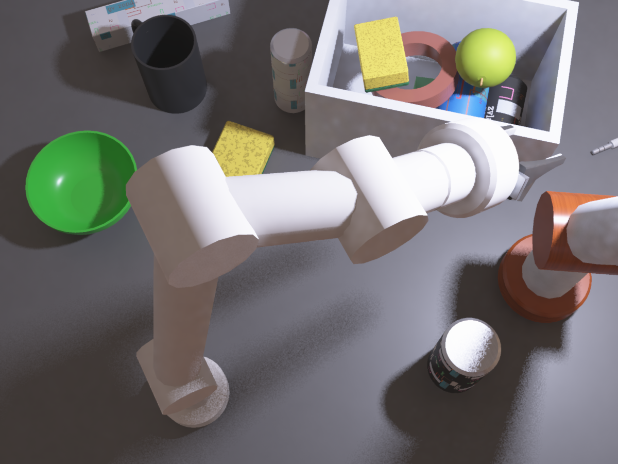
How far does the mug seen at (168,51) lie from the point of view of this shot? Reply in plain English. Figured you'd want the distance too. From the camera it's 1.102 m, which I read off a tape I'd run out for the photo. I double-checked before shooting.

The answer is 1.102 m.

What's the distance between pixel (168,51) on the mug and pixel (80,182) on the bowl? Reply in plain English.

I get 0.221 m.

